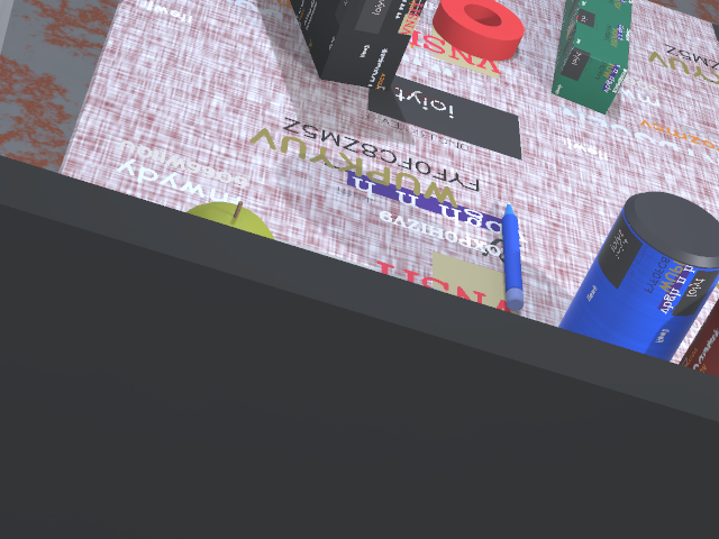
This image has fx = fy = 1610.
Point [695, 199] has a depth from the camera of 118.7 cm.
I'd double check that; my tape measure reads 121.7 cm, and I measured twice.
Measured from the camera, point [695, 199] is 121.7 cm away.
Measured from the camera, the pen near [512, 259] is 104.1 cm away.
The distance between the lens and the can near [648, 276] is 89.8 cm.
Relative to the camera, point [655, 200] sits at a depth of 92.4 cm.
